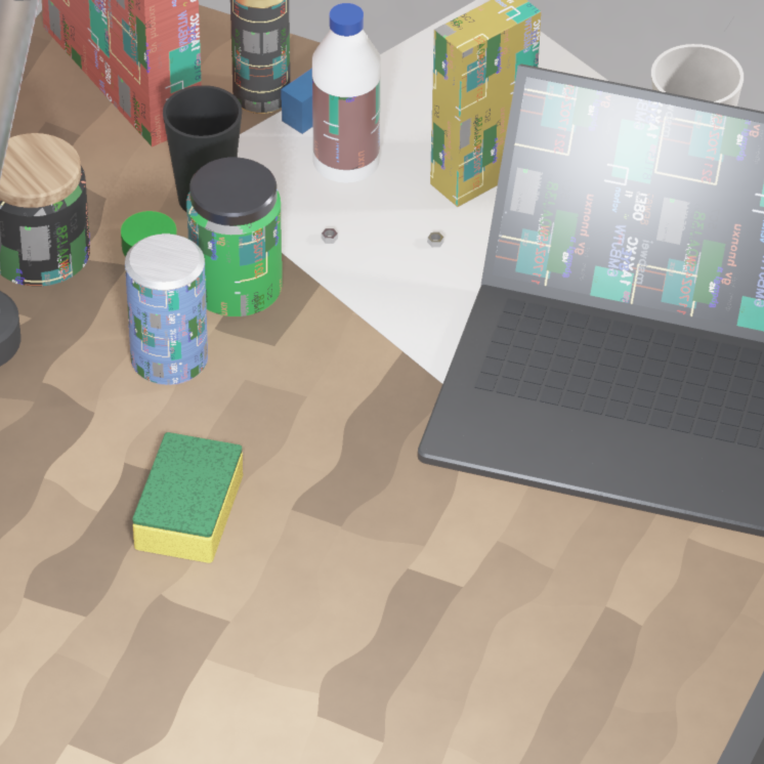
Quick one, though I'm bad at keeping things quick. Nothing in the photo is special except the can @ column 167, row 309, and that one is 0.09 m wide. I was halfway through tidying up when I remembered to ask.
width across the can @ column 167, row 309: 0.09 m
